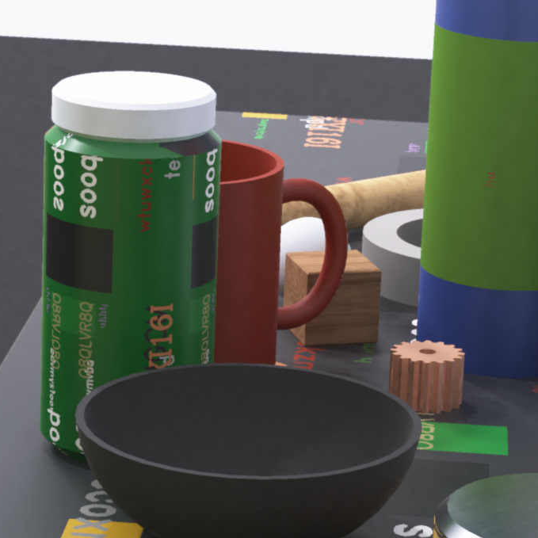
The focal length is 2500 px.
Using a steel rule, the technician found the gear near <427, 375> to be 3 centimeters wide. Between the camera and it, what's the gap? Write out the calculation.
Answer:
Physical size = 3.0 cm (given)
Opposite edges: (389, 375), (462, 379)
Size in pixels = sqrt((462 - 389)^2 + (379 - 375)^2) = 73 px
Depth = focal length * physical size / size in pixels = 2500 * 3.0 / 73 = 102.7 cm
